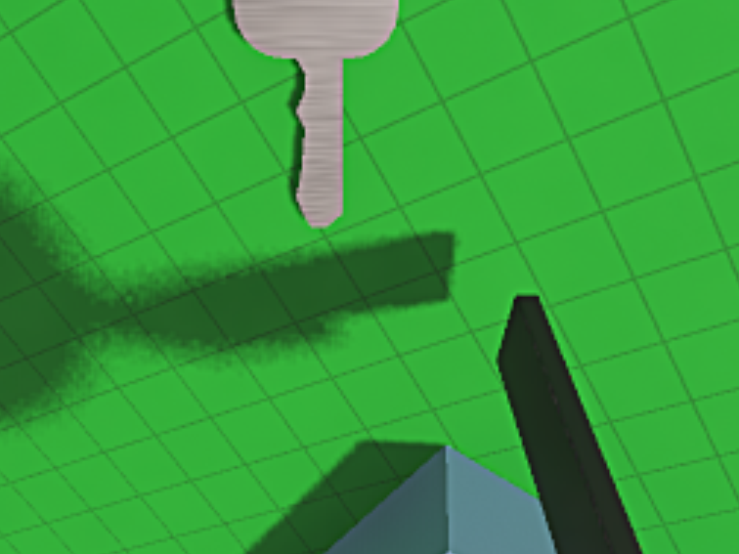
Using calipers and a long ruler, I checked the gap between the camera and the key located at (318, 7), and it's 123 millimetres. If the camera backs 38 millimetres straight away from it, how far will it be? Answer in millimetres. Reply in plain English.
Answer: It works out to 161 millimetres.
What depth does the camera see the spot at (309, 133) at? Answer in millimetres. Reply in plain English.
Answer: The depth is 136 millimetres.
